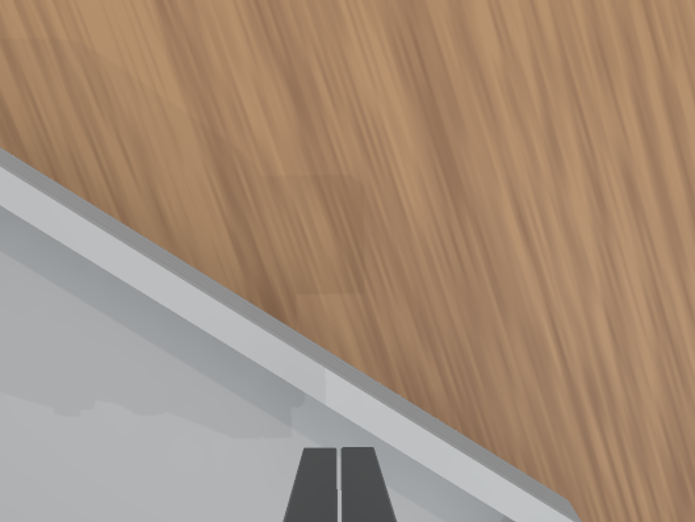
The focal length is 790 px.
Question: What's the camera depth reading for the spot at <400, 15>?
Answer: About 16.1 cm.

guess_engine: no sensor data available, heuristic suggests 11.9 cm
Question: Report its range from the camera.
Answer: About 16.1 cm.

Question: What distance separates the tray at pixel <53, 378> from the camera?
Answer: About 16.9 cm.

